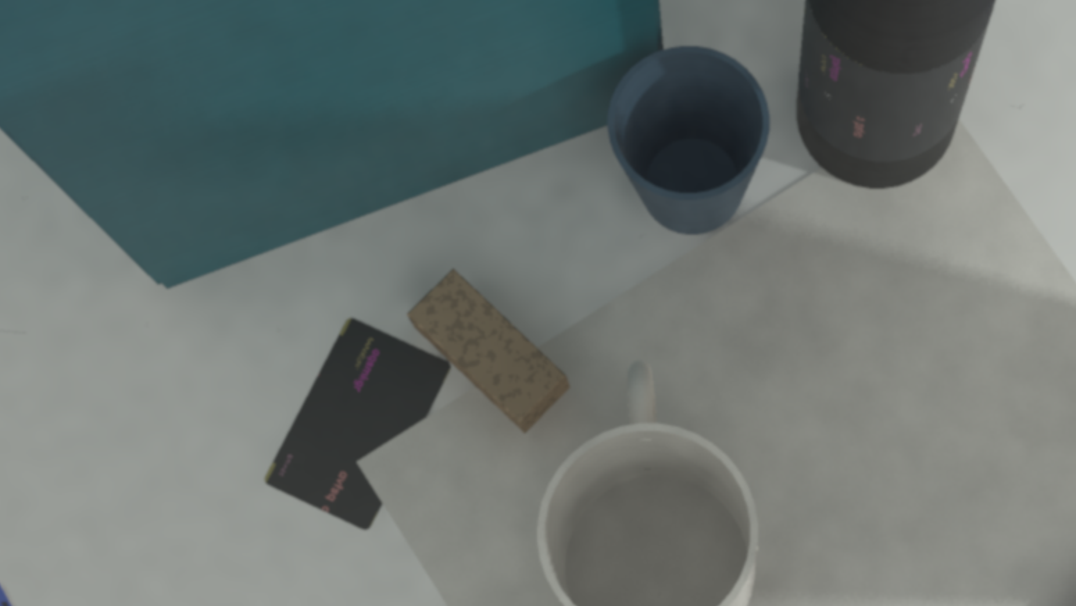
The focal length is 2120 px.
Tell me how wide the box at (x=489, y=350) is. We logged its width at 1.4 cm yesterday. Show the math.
Actual span = 1.4 cm, as given
There's nothing to calculate: the width is 1.4 cm.
